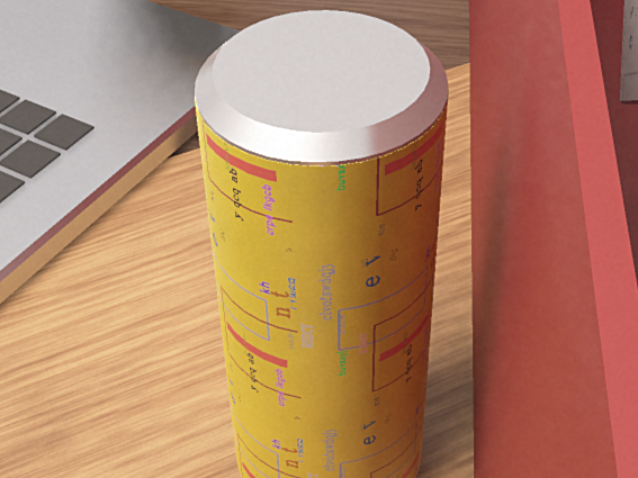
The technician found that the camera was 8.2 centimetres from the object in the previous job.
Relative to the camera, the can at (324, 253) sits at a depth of 22.6 centimetres.
